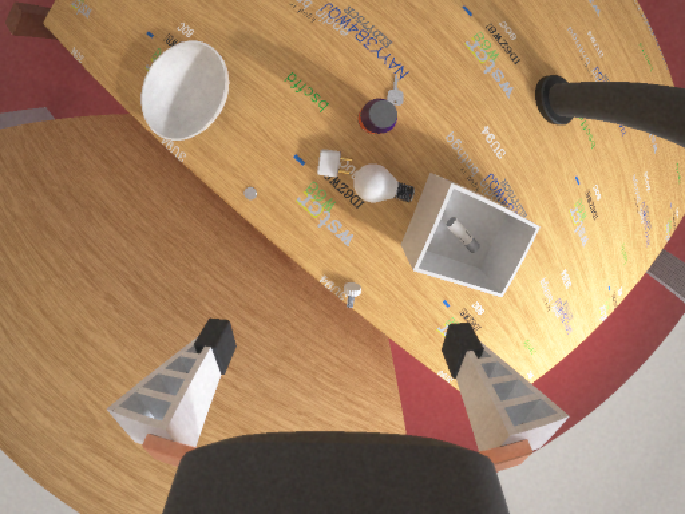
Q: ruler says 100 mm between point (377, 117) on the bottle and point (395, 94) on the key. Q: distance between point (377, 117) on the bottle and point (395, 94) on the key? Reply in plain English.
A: Straight-line distance, point (377, 117) on the bottle to point (395, 94) on the key: 100 mm.
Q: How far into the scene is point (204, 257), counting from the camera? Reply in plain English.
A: The z-distance from the camera to point (204, 257) is 622 mm.
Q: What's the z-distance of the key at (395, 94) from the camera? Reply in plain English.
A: Measured from the camera, the key at (395, 94) is 283 mm away.
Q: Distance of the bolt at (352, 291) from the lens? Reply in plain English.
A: Along the camera's viewing axis, the bolt at (352, 291) is 371 mm out.
